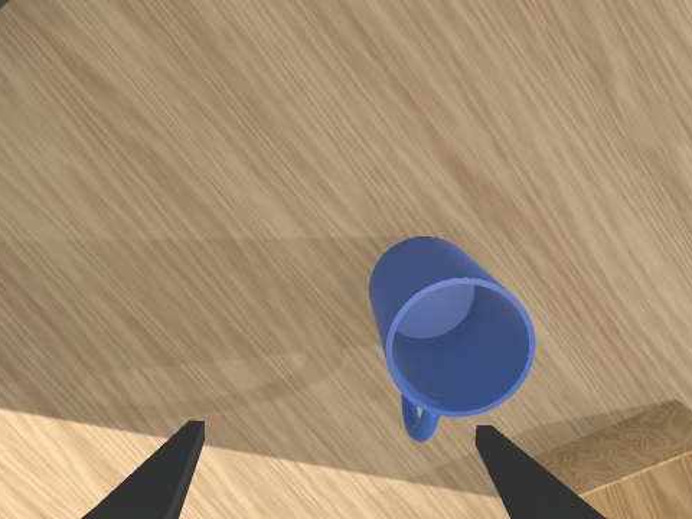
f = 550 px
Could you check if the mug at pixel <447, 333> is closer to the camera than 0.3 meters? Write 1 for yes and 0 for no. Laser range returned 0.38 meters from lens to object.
0
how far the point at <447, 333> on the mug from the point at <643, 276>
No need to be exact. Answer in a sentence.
The point at <447, 333> on the mug and the point at <643, 276> are 0.14 meters apart.
